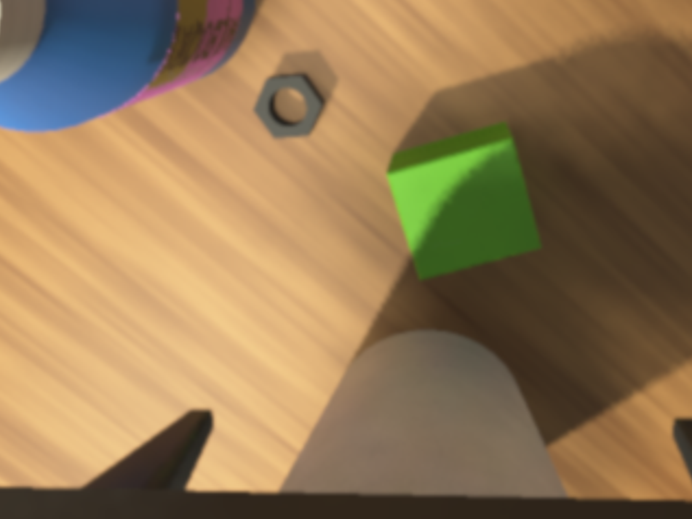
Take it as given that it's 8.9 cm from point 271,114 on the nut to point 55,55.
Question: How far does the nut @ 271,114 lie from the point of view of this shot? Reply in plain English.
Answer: 21.7 cm.

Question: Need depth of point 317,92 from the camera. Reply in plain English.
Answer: 21.7 cm from the camera.

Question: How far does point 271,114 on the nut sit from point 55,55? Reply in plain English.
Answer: It's 8.9 cm, as stated.

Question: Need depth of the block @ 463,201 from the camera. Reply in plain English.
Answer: It's 19.9 cm away.

